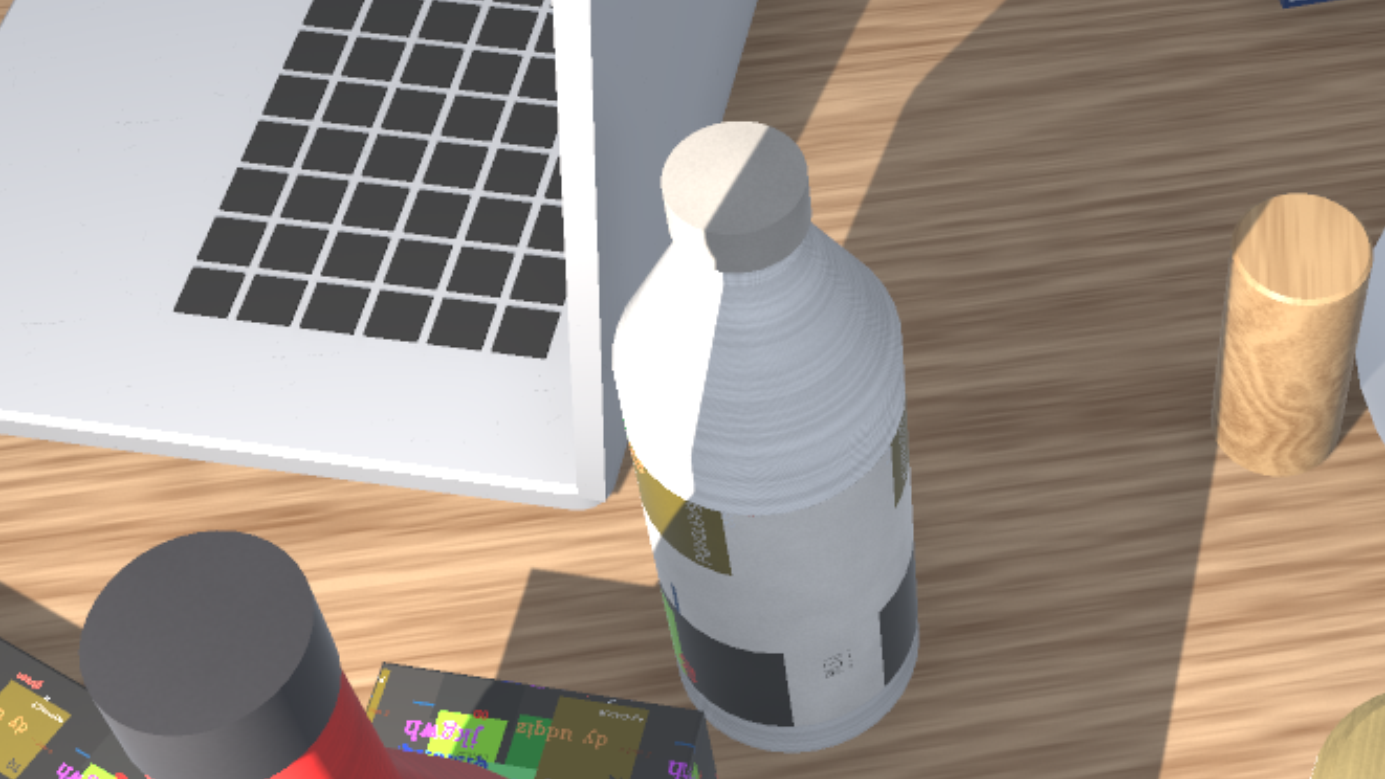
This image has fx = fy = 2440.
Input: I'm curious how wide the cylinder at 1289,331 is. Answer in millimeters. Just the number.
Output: 35
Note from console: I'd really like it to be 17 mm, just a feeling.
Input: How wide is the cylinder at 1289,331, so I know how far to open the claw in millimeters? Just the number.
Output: 35
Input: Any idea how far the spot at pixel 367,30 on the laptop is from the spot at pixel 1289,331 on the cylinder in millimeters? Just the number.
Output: 323
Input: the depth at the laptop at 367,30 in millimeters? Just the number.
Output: 775
